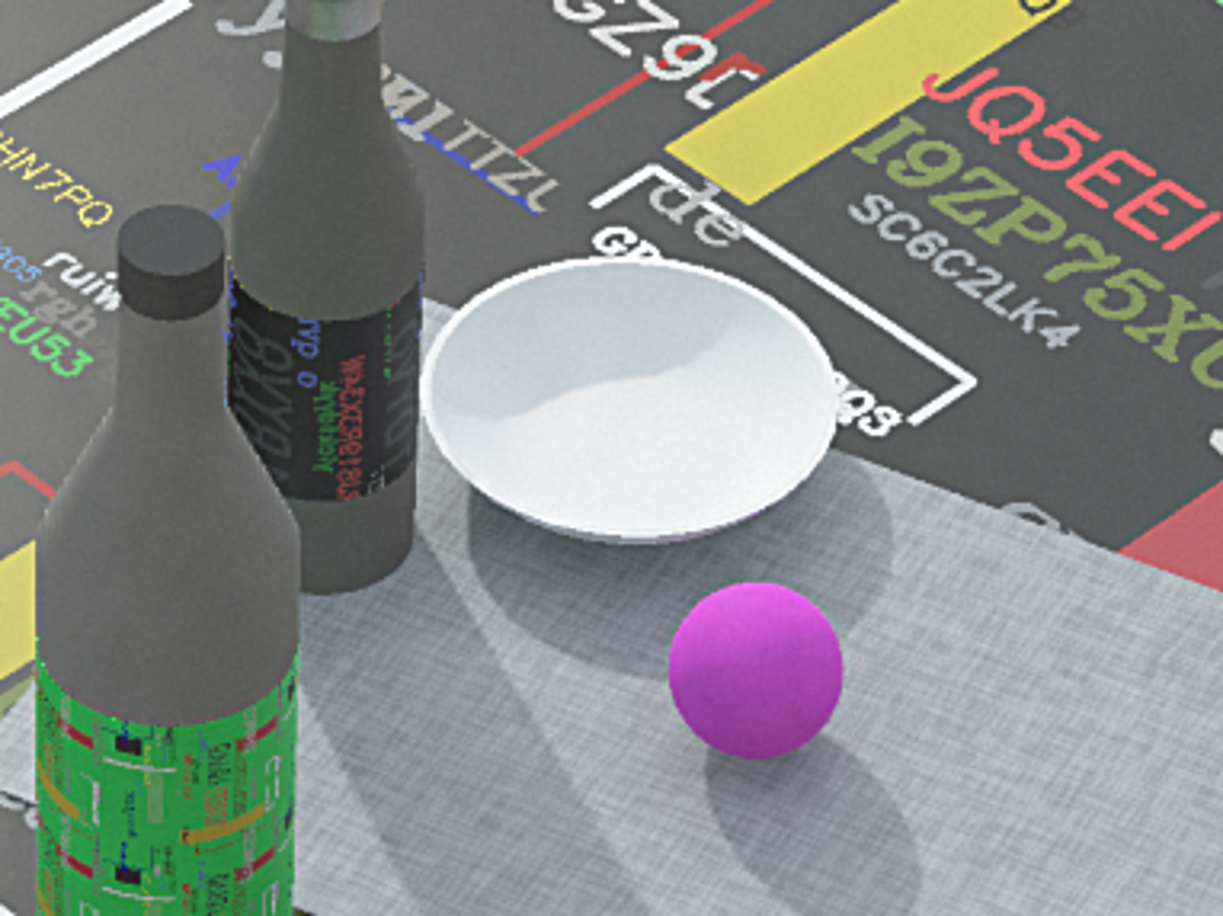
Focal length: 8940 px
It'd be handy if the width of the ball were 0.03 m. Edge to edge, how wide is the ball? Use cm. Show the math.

Distance ~ 273.7 cm
Endpoints: (670, 670), (843, 670)
Span in pixels = 843 - 670 = 173 px
Physical span = distance * span in pixels / focal length = 273.7 * 173 / 8940 = 5.3 cm
